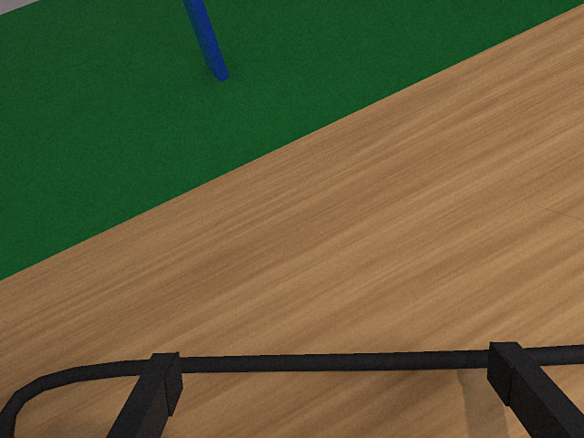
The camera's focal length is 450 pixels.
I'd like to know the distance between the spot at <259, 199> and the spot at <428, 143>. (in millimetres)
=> 101 mm.
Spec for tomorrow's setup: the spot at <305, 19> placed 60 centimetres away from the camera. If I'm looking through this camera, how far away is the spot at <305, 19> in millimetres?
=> 2270 mm.
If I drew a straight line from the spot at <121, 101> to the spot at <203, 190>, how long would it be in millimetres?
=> 2017 mm.
